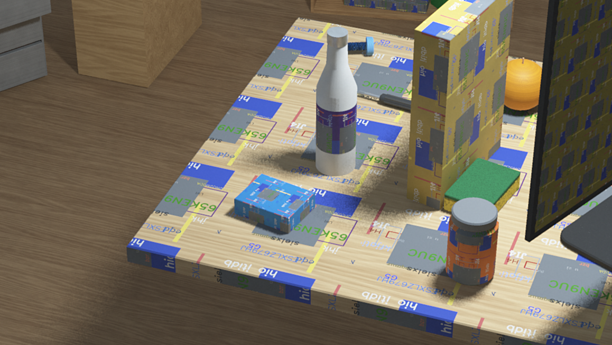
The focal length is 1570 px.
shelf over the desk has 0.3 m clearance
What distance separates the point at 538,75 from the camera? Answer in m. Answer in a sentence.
It's roughly 2.47 m from the lens.
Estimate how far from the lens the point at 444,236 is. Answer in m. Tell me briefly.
Estimated at 2.24 m.
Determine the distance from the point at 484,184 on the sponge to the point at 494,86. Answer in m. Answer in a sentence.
They're about 0.15 m apart.
